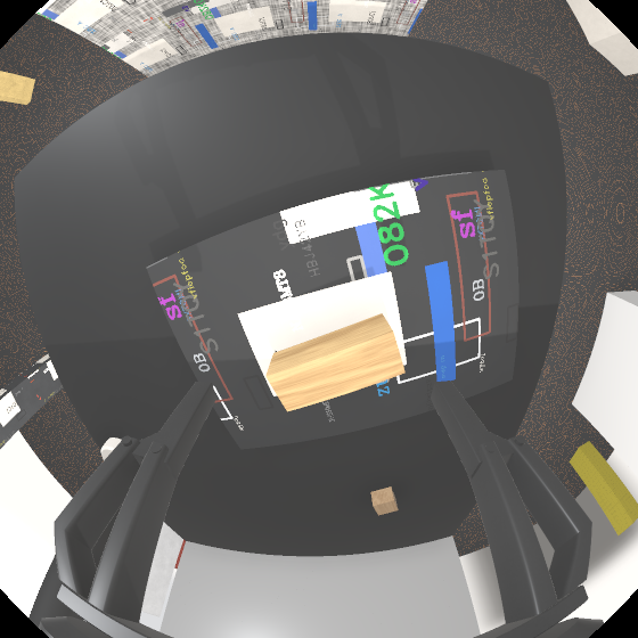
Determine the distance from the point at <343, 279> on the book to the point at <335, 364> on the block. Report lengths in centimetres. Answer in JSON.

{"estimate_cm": 4.9}

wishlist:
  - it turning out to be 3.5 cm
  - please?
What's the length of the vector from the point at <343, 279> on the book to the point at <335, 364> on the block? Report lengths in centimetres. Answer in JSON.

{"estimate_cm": 4.9}

